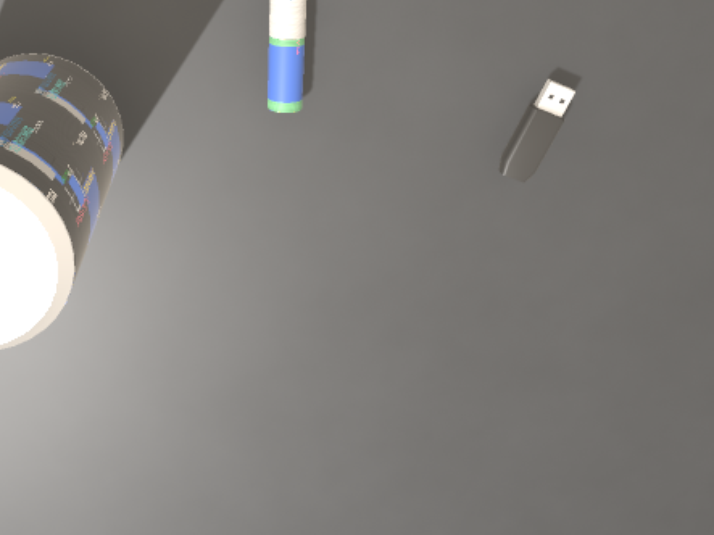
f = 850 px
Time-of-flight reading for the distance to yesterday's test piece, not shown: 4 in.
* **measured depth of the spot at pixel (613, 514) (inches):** 19
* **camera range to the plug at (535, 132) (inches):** 14
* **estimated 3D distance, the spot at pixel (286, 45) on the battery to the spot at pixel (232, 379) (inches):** 7
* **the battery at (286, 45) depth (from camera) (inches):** 13
